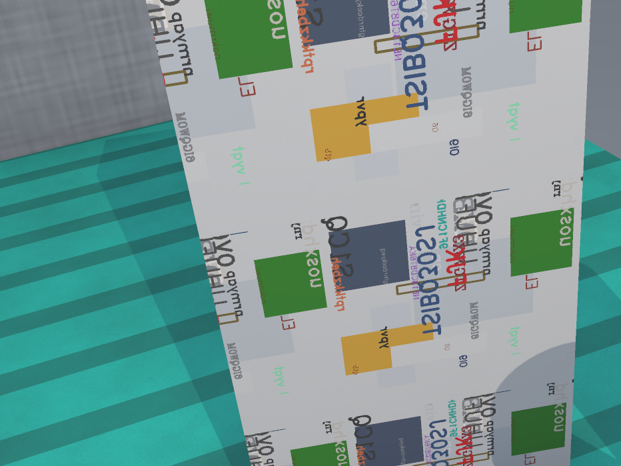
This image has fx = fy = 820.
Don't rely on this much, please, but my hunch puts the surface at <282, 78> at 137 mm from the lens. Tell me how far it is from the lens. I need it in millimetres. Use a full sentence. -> Measured from the camera, the surface at <282, 78> is 177 mm away.
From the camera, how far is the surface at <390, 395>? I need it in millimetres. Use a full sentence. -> Measured from the camera, the surface at <390, 395> is 224 mm away.
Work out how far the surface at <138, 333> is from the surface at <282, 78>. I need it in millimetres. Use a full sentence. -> A straight line from the surface at <138, 333> to the surface at <282, 78> would be 207 mm long.
